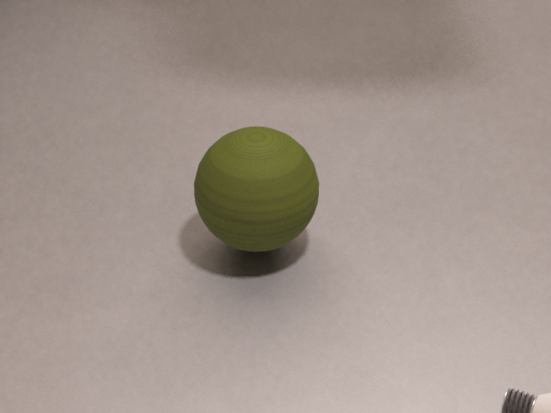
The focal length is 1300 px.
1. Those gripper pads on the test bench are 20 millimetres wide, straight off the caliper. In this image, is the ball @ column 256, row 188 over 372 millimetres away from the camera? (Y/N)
Y
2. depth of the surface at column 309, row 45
761 millimetres
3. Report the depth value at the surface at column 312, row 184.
577 millimetres
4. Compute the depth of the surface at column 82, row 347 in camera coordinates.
545 millimetres
